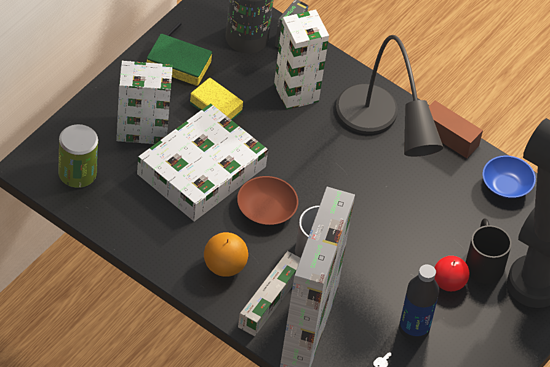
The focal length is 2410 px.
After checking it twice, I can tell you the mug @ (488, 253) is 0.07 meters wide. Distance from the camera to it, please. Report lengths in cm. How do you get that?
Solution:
Real span ≈ 7.0 cm (as stated)
Edge pixels: (469, 247), (507, 257)
Apparent span = √((507 − 469)² + (257 − 247)²) = 39 px
Distance = focal length × real span / apparent span = 2410 × 7.0 / 39 = 432.6 cm
